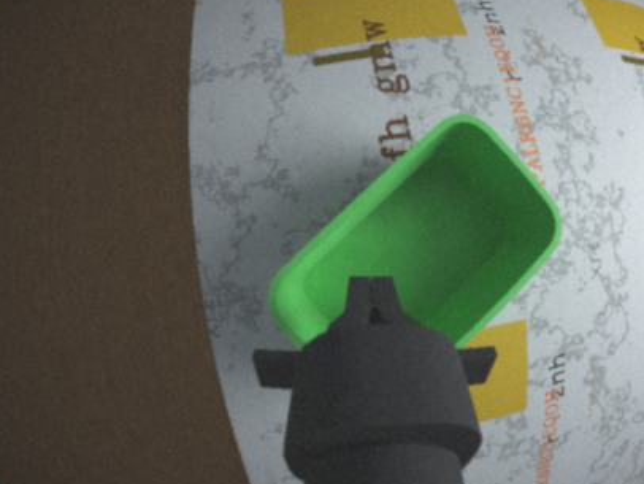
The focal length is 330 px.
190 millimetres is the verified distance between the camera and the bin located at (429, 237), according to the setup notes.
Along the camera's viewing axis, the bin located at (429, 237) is 190 millimetres out.
